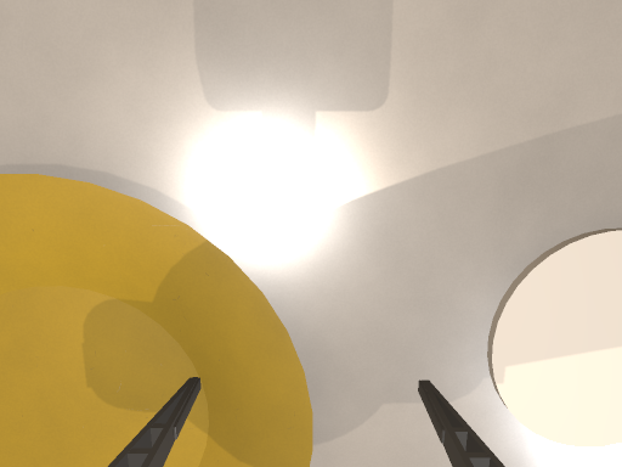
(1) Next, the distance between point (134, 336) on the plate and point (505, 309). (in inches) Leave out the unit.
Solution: 5.7
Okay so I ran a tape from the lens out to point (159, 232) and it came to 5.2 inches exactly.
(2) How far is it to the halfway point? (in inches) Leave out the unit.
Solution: 2.6
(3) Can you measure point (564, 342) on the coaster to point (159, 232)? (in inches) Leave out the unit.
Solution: 6.4
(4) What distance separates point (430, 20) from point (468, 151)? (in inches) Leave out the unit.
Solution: 1.9
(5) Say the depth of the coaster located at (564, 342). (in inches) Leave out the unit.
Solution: 6.2
